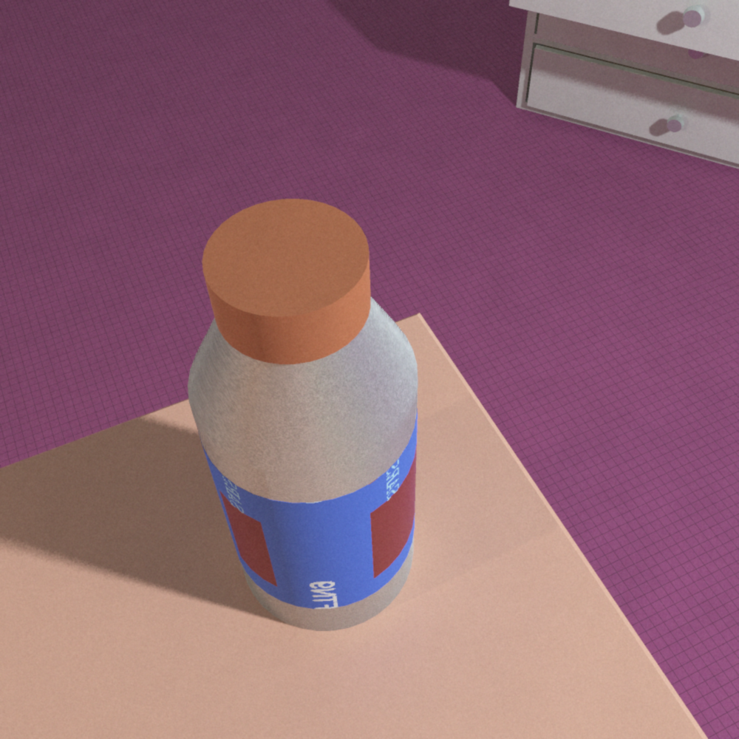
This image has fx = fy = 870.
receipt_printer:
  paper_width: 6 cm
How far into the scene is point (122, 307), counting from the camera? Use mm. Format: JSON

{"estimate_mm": 1339}

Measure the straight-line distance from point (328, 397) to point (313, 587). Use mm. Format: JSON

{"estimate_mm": 67}

